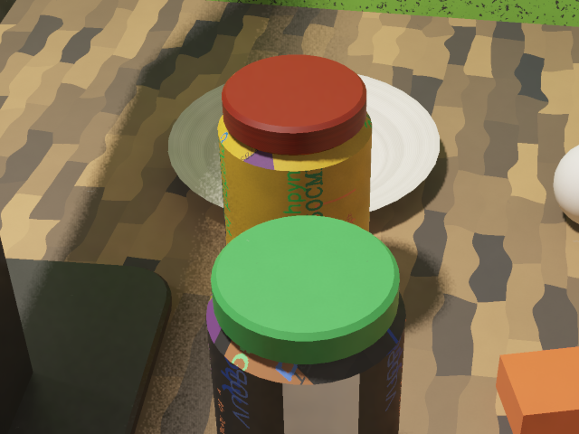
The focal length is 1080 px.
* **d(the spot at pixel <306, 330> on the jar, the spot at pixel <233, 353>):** 1.3 inches
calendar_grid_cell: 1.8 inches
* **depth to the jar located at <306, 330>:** 14.3 inches
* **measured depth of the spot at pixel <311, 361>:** 14.4 inches
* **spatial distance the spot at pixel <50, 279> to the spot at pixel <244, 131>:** 6.3 inches
